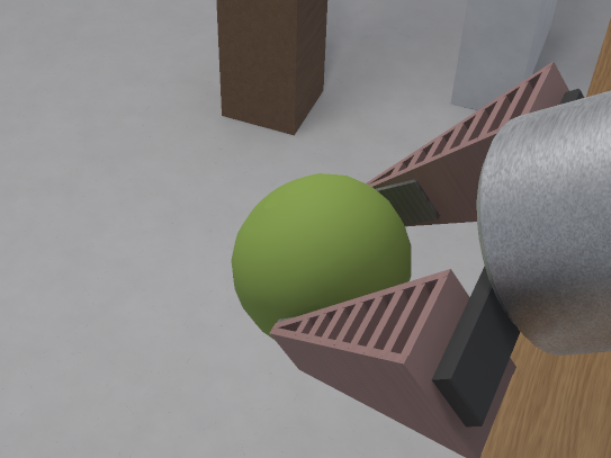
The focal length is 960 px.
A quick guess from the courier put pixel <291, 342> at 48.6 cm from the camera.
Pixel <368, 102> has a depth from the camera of 212 cm.
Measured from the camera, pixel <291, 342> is 29.6 cm away.
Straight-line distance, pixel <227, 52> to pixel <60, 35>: 54.6 cm.
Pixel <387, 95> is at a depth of 214.2 cm.
